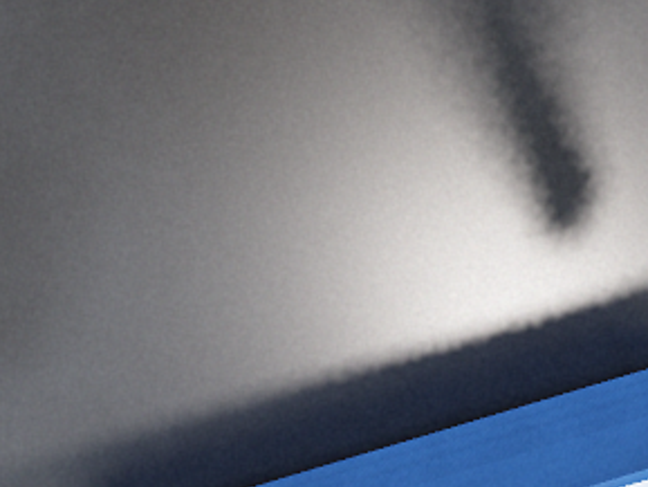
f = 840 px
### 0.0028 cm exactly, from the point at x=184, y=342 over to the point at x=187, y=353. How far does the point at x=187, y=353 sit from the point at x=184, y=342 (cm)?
It looks closer to 0.2 cm, so I'd double-check that 0.0028 cm.

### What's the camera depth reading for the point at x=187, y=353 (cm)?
About 13.9 cm.

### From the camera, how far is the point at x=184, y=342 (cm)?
About 13.8 cm.

